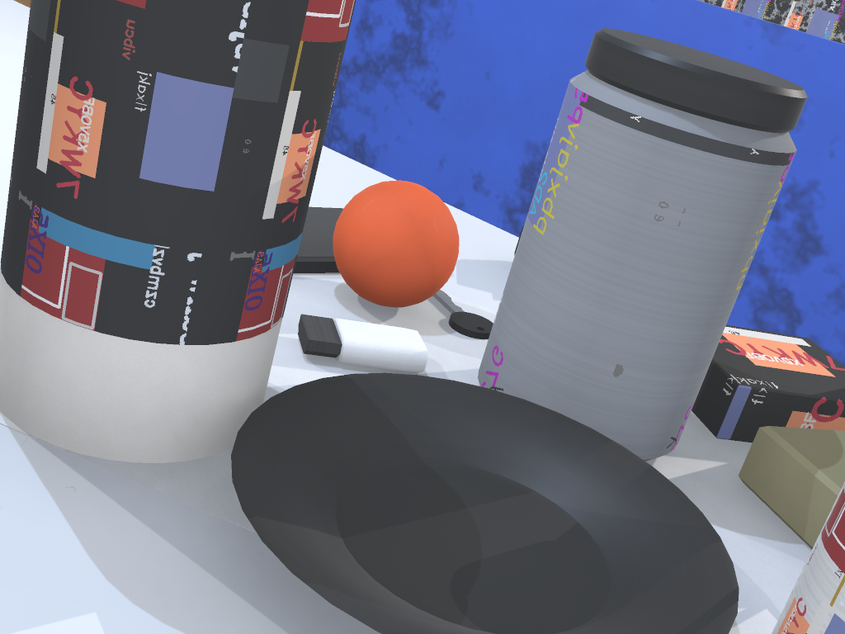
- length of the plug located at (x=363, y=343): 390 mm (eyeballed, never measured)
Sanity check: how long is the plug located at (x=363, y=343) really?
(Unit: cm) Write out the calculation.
Depth ≈ 40.9 cm
Edges: (298, 335), (426, 352)
Span in pixels = sqrt((426 - 298)^2 + (352 - 335)^2) = 129 px
Focal length ≈ 1040 px
Real span = depth * span in pixels / focal length = 40.9 * 129 / 1040 = 5.1 cm
